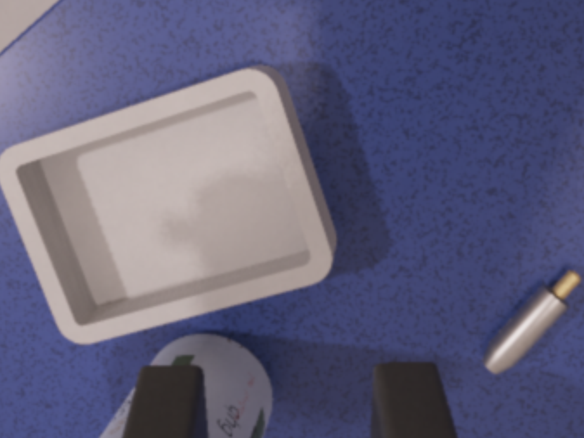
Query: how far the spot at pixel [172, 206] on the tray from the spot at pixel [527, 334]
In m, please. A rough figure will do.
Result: 0.14
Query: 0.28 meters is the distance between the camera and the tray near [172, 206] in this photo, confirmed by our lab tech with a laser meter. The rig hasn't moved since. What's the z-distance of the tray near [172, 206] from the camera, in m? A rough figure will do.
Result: 0.28
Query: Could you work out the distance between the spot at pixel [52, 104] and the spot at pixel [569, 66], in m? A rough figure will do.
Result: 0.19
